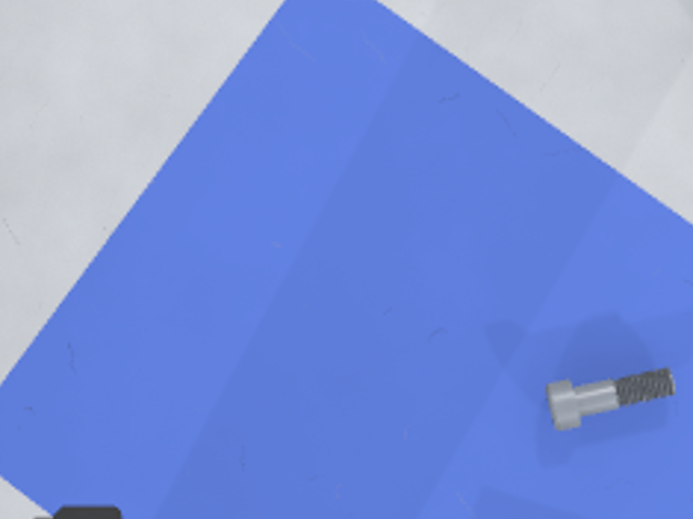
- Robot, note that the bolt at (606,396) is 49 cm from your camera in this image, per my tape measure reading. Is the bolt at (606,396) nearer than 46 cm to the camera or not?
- No.
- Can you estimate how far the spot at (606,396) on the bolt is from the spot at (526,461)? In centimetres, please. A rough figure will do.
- Roughly 5 cm.
